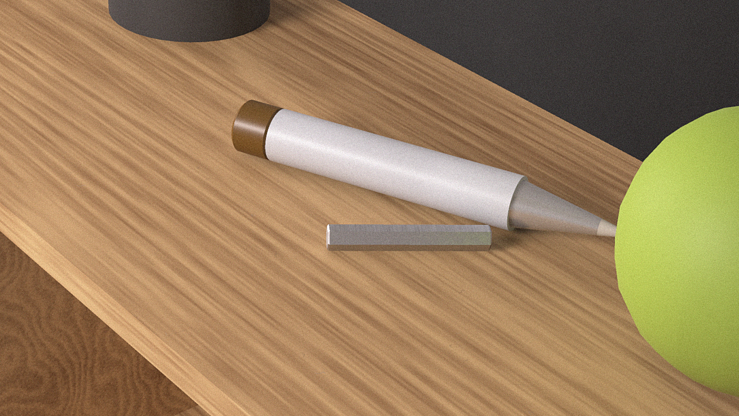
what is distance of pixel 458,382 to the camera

0.385 m

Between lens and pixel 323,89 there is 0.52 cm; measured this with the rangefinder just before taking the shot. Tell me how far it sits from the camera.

I think there's been a mix-up: it looks like 0.524 m, not 0.52 cm.

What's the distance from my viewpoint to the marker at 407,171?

0.452 m

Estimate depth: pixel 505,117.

0.514 m

